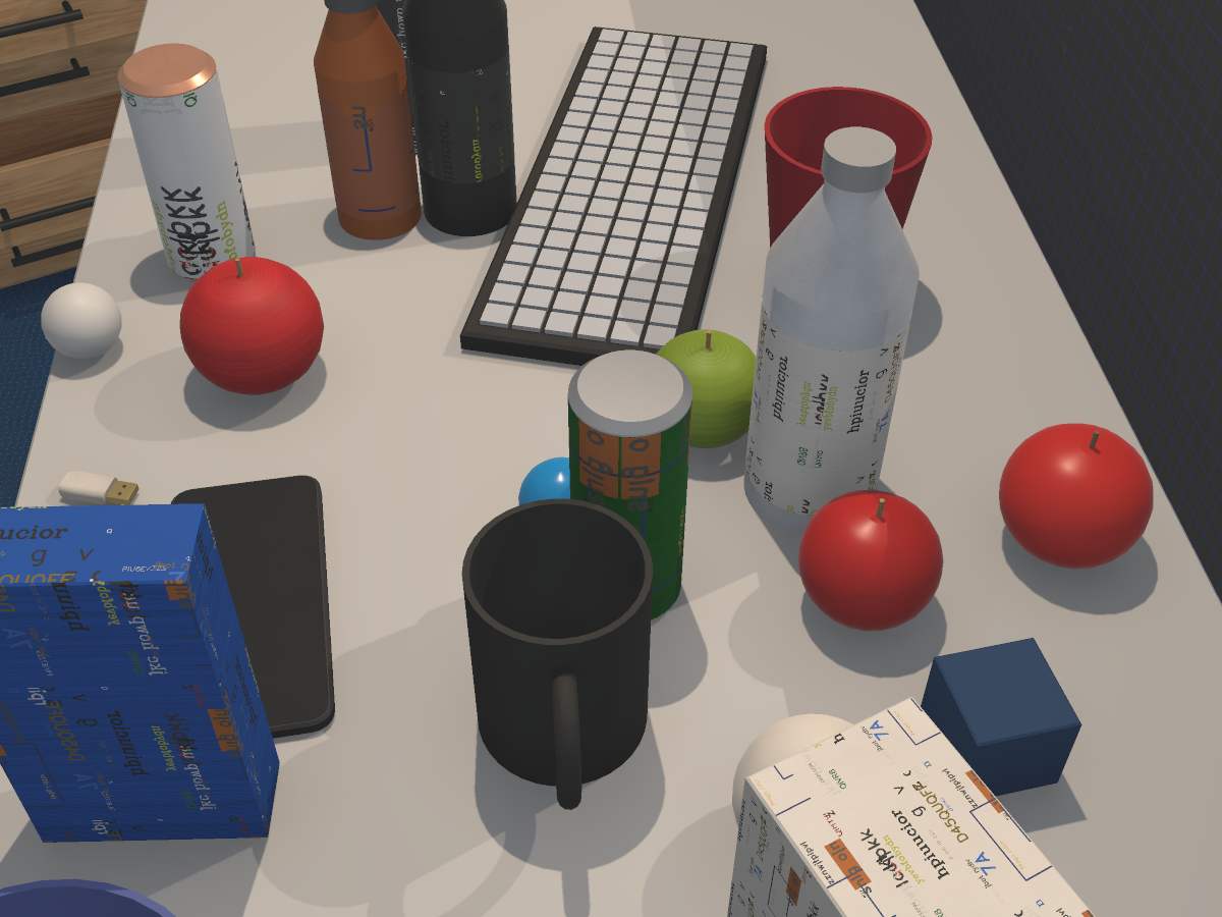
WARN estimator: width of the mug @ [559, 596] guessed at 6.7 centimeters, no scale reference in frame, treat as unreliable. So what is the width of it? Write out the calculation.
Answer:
Depth ~ 58.7 cm
Opposite edges: (470, 654), (649, 654)
Span in pixels = 649 - 470 = 179 px
Focal length ~ 1430 px
Physical span = depth * span in pixels / focal length = 58.7 * 179 / 1430 = 7.3 cm
